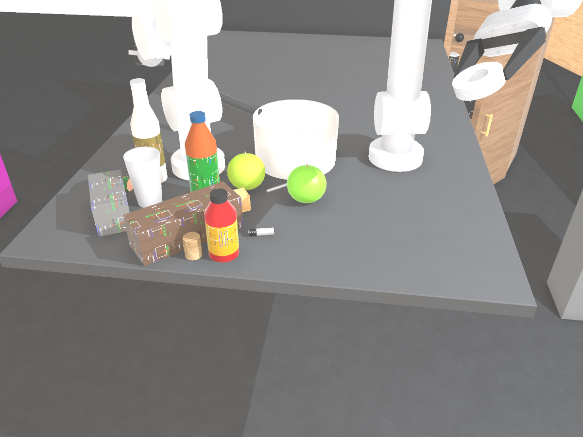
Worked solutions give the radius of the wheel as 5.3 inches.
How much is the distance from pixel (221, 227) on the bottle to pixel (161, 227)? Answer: About 4.4 inches.
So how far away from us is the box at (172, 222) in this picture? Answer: About 36.4 inches.
